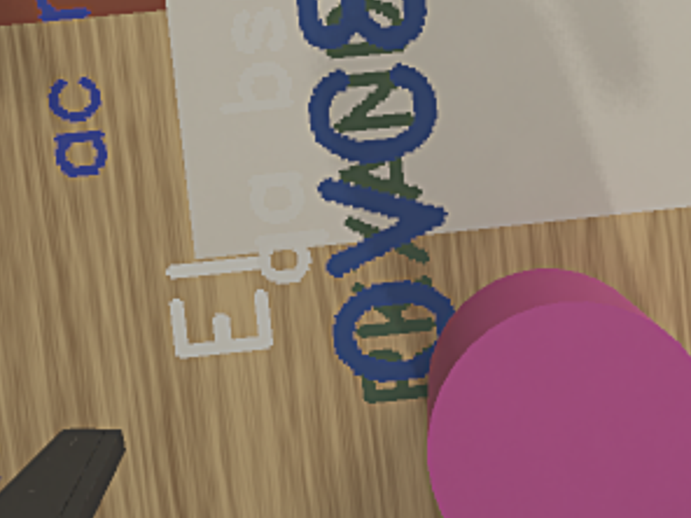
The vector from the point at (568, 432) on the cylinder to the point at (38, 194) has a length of 9.8 centimeters.
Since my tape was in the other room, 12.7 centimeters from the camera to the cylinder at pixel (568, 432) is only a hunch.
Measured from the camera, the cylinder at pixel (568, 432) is 12.5 centimeters away.
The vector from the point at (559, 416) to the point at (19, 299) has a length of 9.5 centimeters.
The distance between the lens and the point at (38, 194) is 16 centimeters.
